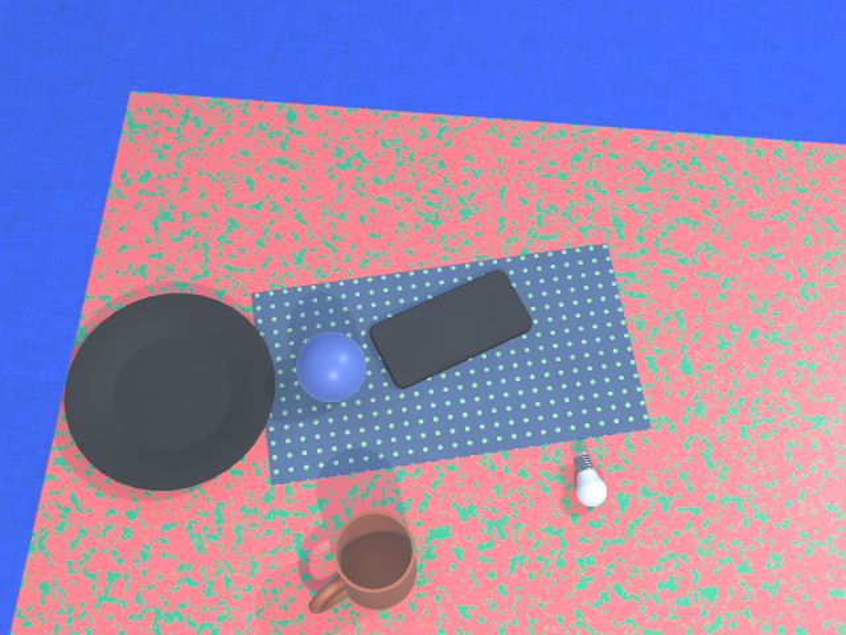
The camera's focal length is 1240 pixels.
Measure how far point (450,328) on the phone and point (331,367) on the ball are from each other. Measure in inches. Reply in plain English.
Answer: From point (450,328) on the phone to point (331,367) on the ball it is 5.5 inches.
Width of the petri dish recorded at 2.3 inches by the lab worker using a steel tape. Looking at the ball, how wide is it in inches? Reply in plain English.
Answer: Width-wise, the ball comes in at 2.5 inches.
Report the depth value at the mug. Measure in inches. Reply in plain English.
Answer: Measured from the camera, the mug is 44.5 inches away.
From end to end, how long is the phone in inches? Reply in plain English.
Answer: The span of the phone along its longest direction is 5.9 inches.
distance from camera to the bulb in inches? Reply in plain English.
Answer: The bulb is at a depth of 44.7 inches.
